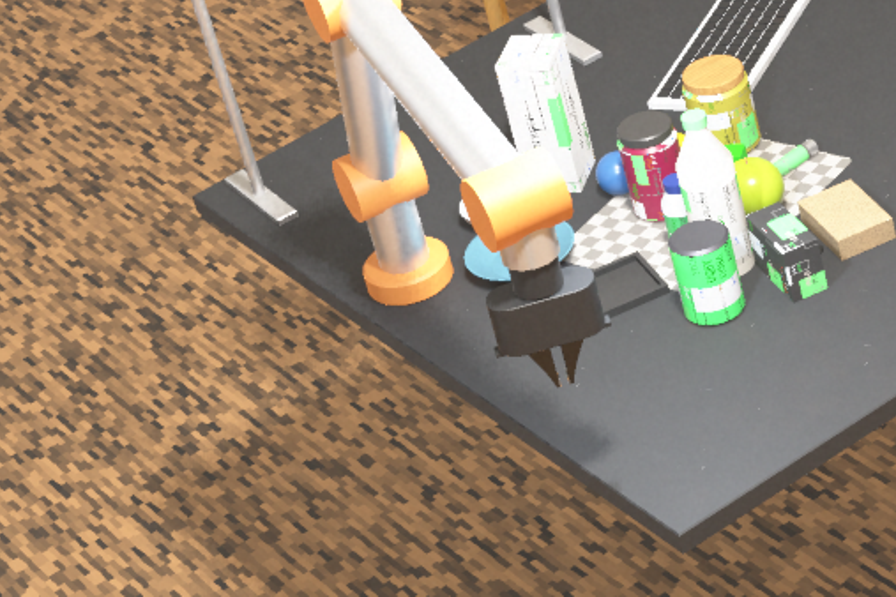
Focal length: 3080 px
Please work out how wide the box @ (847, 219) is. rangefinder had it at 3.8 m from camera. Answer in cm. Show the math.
Distance ≈ 380.0 cm (your figure)
Edge pixels: (814, 233), (878, 206)
Apparent size = sqrt((878 - 814)^2 + (233 - 206)^2) = 69 px
True size = distance * apparent size / focal length = 380.0 * 69 / 3080 = 8.5 cm
